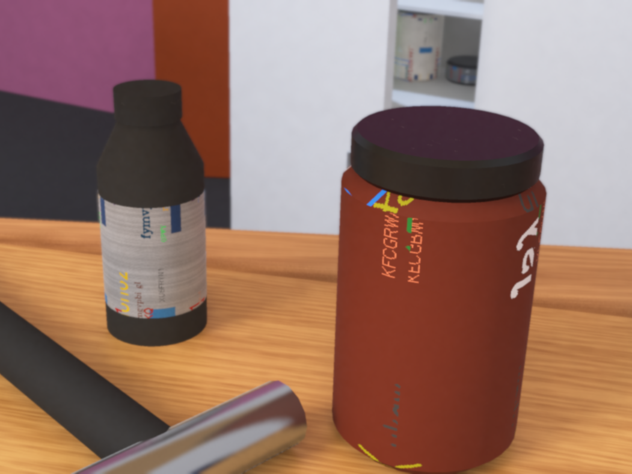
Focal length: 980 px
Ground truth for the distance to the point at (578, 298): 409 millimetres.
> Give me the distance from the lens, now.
409 millimetres
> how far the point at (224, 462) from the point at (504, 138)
116 millimetres
